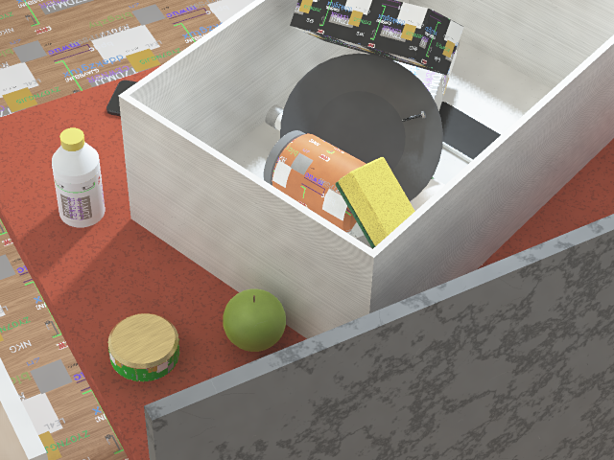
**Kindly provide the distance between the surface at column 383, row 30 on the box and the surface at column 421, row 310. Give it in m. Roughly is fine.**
Roughly 0.4 m

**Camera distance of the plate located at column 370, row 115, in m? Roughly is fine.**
Roughly 1.9 m

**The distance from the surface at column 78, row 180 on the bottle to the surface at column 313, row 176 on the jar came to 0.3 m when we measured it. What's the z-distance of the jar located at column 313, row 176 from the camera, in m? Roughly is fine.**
Roughly 1.6 m

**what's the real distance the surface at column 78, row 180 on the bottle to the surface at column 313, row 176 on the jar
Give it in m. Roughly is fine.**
0.3 m

